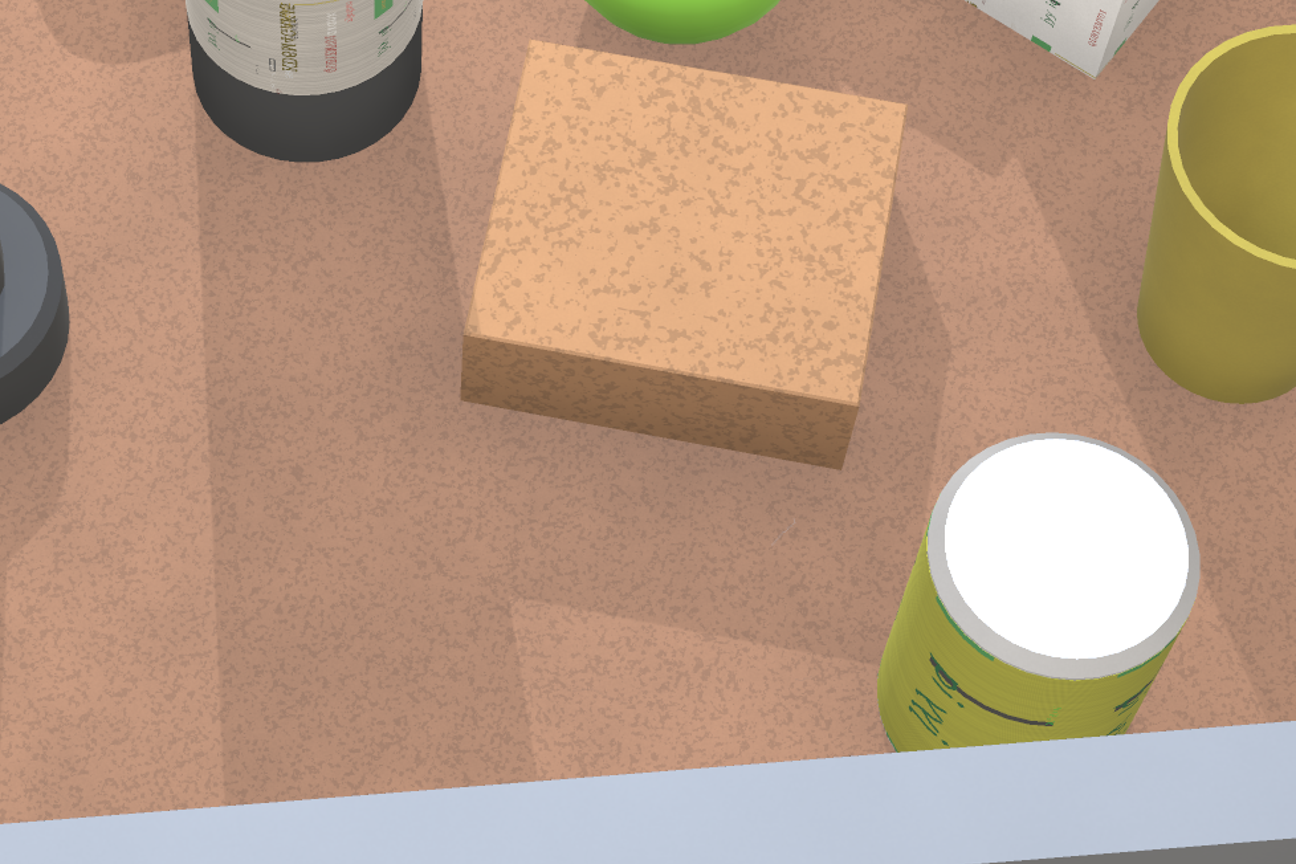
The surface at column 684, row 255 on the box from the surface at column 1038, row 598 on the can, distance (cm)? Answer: 18cm.
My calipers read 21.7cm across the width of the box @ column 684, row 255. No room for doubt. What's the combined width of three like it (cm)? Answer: 65.1cm.
